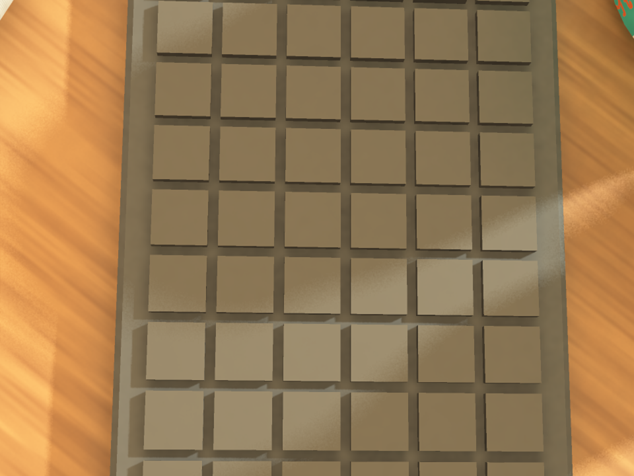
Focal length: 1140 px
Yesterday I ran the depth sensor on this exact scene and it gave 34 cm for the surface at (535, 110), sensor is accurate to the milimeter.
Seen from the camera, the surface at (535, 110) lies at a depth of 34 cm.
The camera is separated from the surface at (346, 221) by 33 cm.
